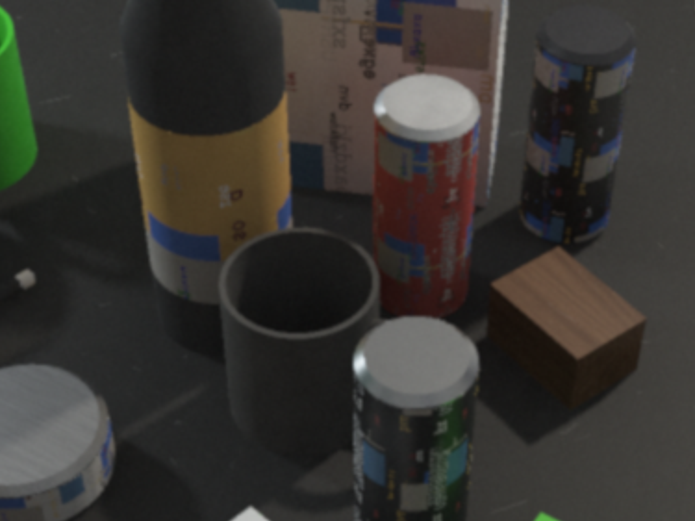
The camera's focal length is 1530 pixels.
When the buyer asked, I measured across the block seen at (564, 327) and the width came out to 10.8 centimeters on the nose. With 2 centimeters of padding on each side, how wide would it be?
14.8 centimeters

